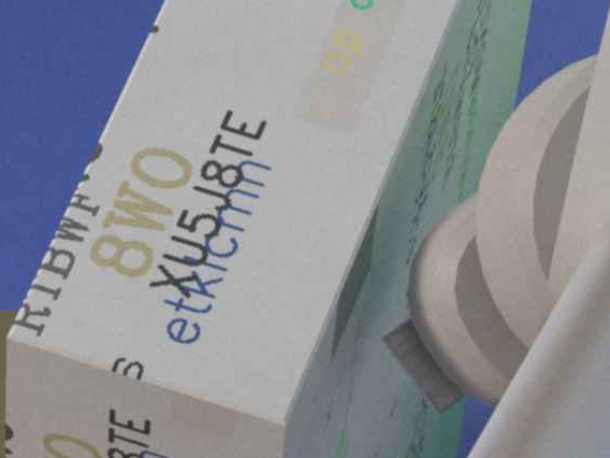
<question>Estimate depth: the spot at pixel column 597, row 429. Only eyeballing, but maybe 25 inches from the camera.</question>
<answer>23.1 inches</answer>
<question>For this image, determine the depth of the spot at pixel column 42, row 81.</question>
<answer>49.8 inches</answer>
